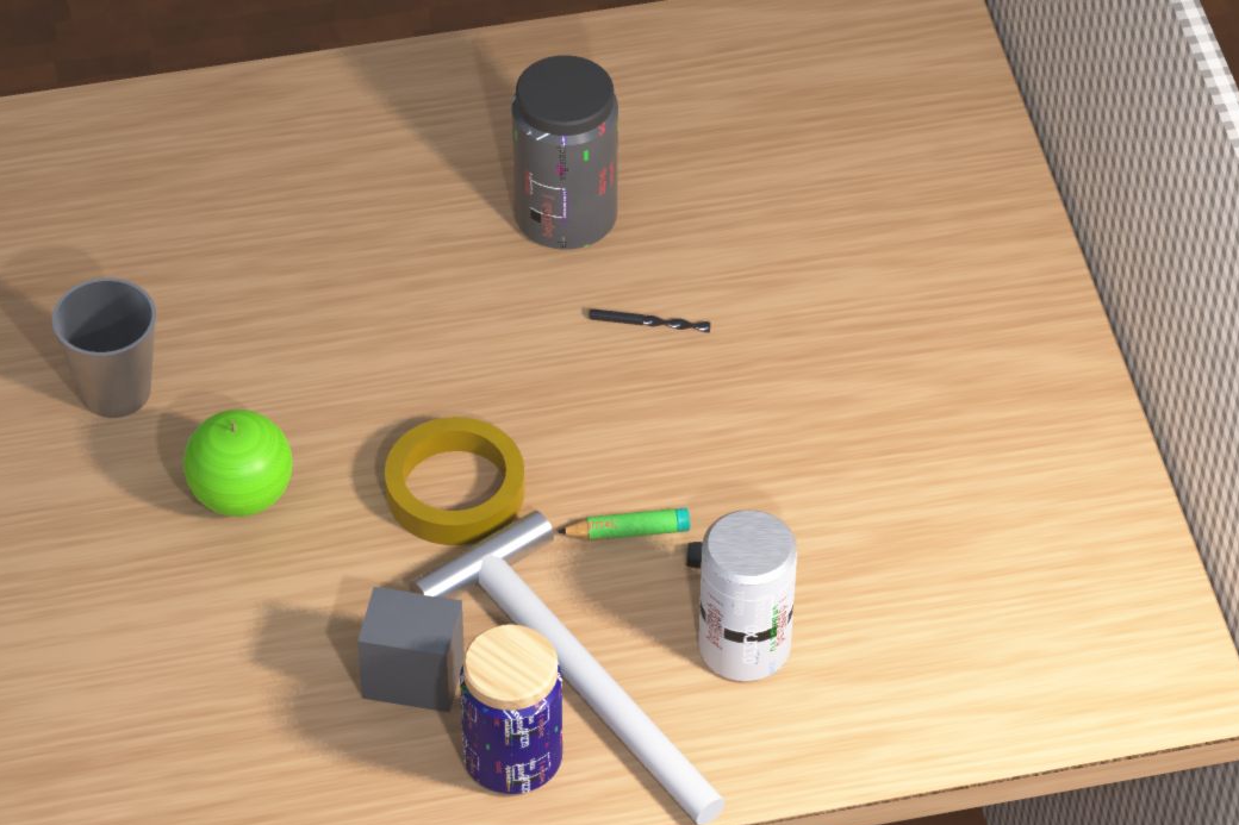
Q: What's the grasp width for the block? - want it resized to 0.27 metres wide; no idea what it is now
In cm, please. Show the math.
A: Depth ≈ 270.8 cm
Endpoints: (358, 640), (462, 657)
Apparent size = √((462 - 358)² + (657 - 640)²) = 105 px
Focal length ≈ 3870 px
Actual size = depth × apparent size / focal length = 270.8 × 105 / 3870 = 7.3 cm
